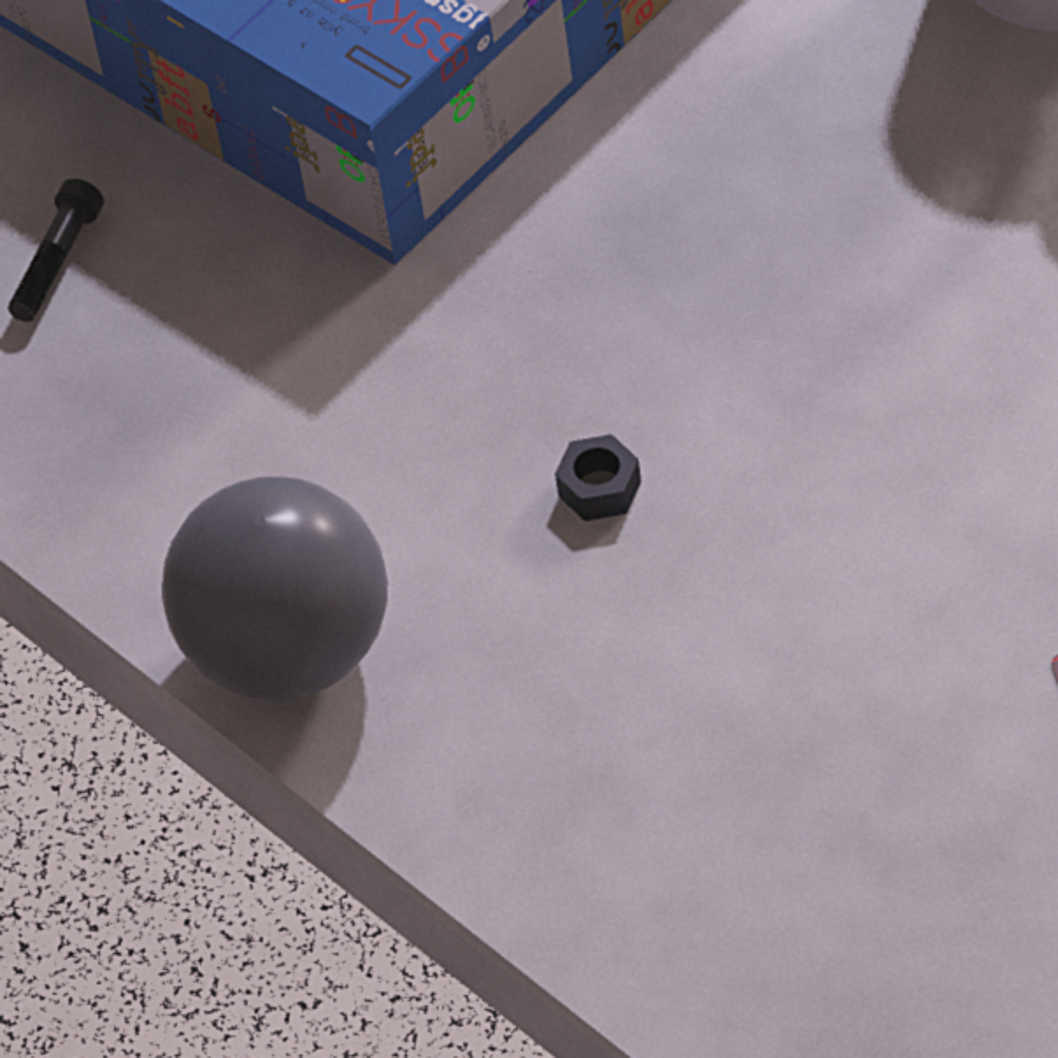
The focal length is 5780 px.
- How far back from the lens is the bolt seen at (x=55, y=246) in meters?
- 1.55 m
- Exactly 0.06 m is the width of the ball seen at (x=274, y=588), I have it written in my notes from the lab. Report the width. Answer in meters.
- 0.06 m
